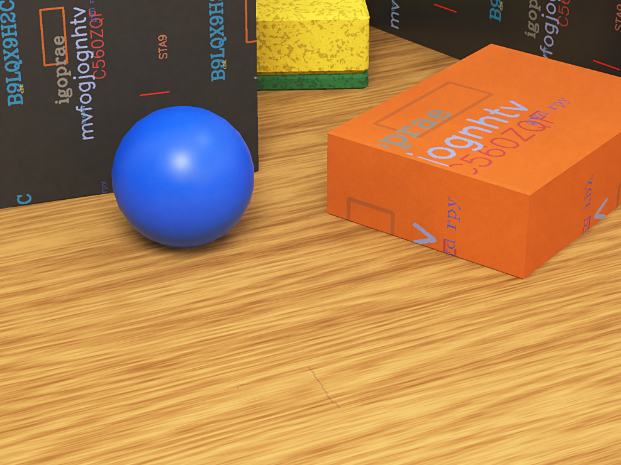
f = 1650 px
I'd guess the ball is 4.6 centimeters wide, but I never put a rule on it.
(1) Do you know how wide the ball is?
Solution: ~4.2 centimeters
